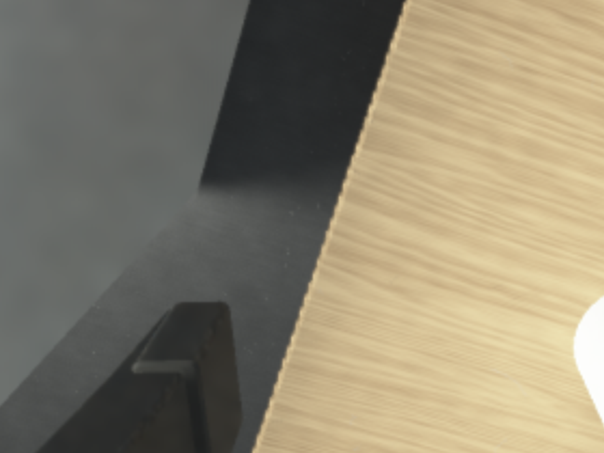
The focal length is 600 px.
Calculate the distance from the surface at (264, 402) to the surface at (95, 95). 30 inches
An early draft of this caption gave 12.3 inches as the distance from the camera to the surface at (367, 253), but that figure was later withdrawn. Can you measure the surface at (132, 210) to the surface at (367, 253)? 17.6 inches
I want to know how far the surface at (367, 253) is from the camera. 11.6 inches
